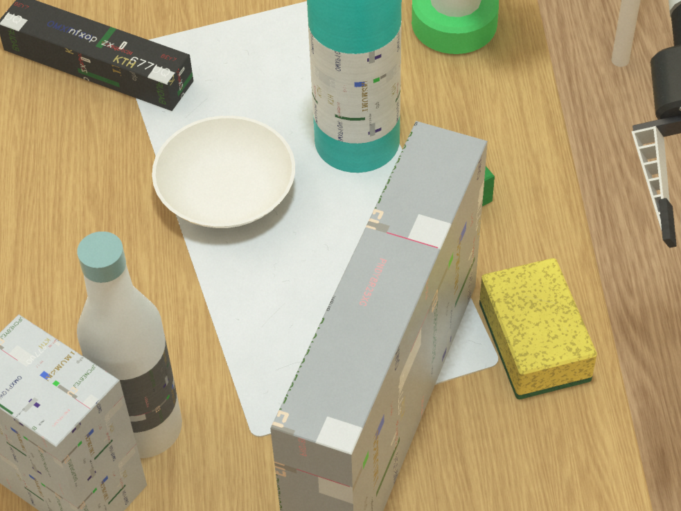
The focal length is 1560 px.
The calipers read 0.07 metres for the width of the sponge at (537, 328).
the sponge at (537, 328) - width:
0.07 metres.
